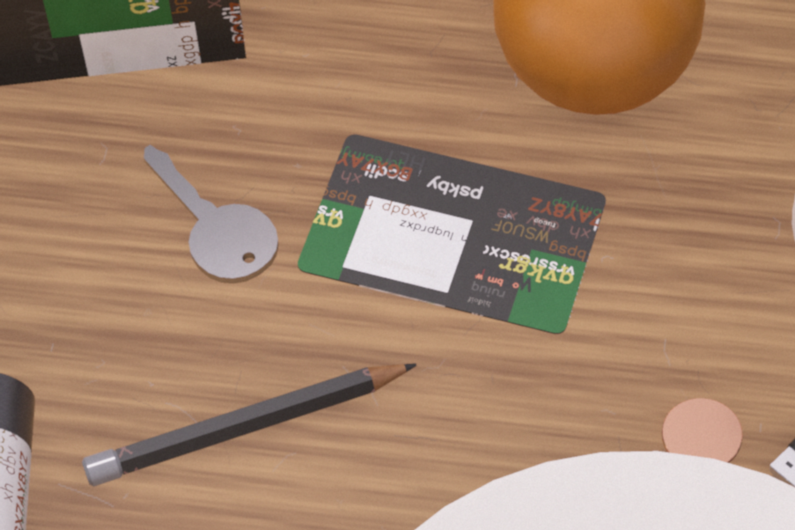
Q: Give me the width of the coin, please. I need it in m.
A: 0.023 metres
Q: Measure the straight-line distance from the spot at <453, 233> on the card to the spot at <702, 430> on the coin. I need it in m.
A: 0.103 metres
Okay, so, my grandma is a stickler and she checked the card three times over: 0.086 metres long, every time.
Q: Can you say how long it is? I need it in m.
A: 0.086 metres
